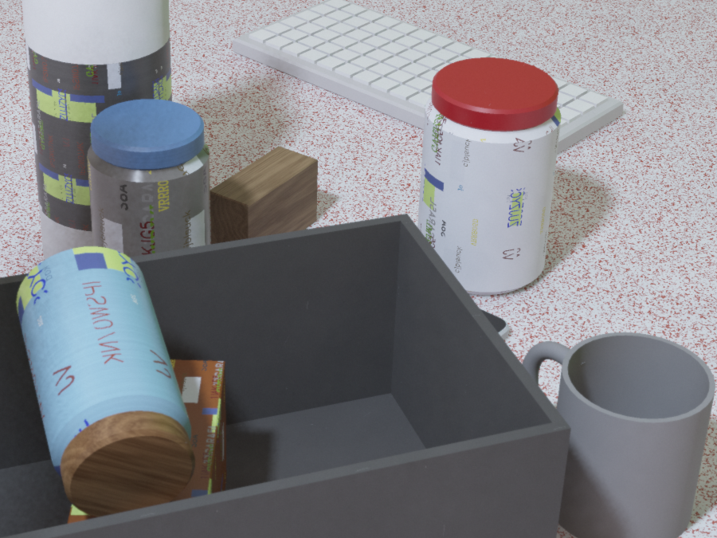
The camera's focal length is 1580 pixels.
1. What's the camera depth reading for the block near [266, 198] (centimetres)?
102.5 cm
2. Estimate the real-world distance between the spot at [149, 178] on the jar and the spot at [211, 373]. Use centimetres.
15.3 cm
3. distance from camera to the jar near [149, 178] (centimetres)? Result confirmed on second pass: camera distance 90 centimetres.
90 cm
